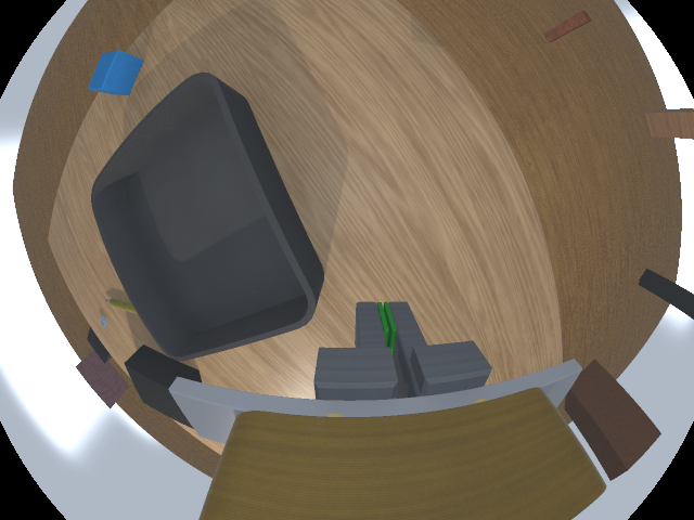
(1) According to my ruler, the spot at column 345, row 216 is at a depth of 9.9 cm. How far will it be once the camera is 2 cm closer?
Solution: 7.9 cm
